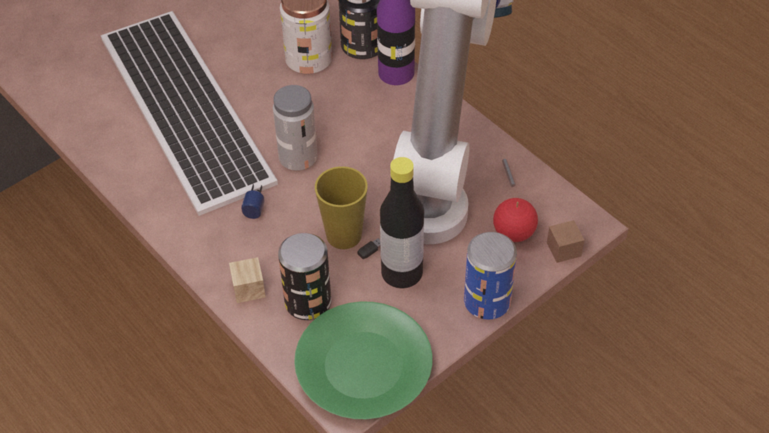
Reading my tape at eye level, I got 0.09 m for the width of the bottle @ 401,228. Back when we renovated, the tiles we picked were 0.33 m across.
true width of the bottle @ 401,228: 0.09 m.
